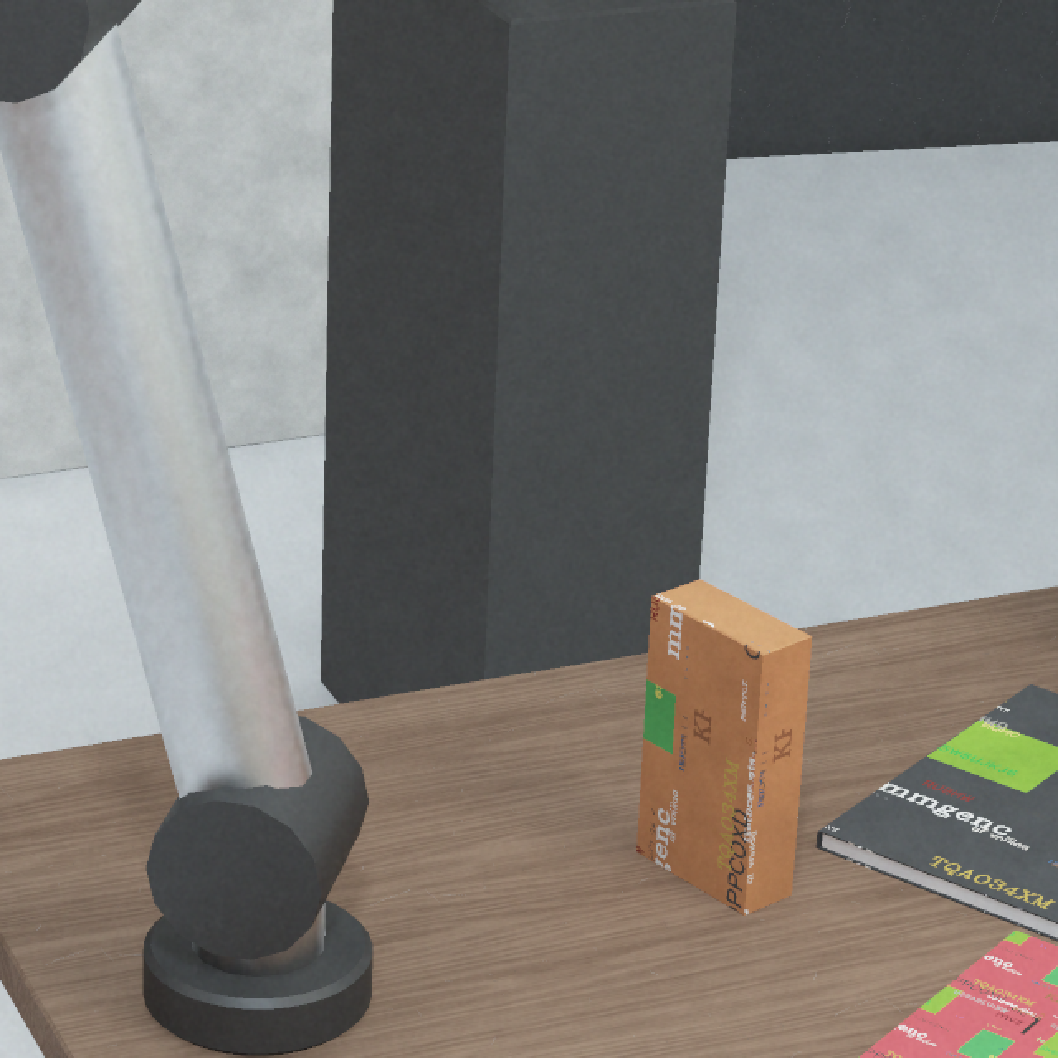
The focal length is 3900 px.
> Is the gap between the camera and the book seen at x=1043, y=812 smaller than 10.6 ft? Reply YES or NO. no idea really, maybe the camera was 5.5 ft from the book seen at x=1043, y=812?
YES
